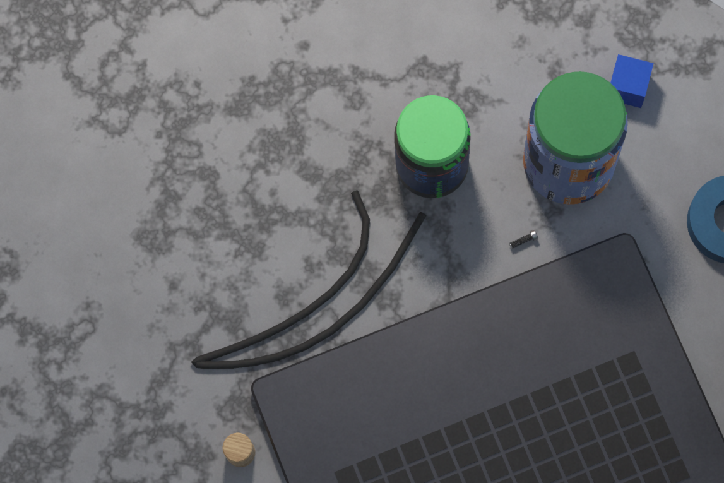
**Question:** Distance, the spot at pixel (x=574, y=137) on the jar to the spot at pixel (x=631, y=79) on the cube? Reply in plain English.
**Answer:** 14 cm or so.

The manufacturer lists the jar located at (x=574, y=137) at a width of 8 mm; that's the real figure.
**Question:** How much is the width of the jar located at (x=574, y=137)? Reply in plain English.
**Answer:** It looks closer to 8 cm, so I'd double-check that 8 mm.

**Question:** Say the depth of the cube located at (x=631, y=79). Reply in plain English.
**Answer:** 163 cm or so.

